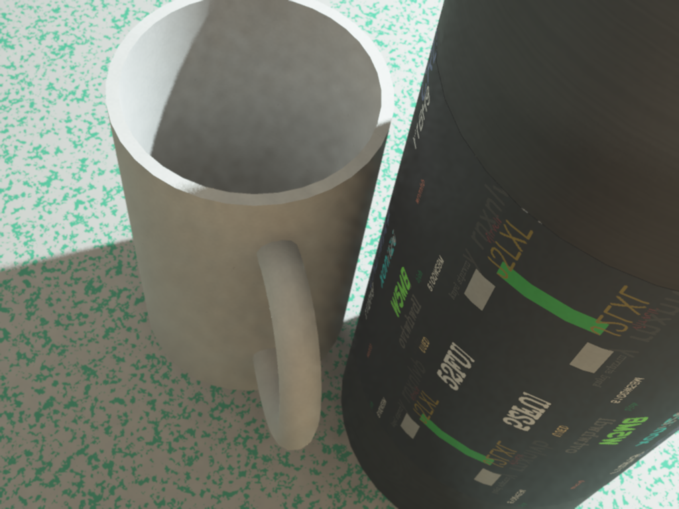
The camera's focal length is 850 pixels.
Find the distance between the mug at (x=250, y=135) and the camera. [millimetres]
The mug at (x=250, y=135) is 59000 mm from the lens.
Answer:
I think there's been a mix-up: it looks like 264 mm, not 59000 mm.
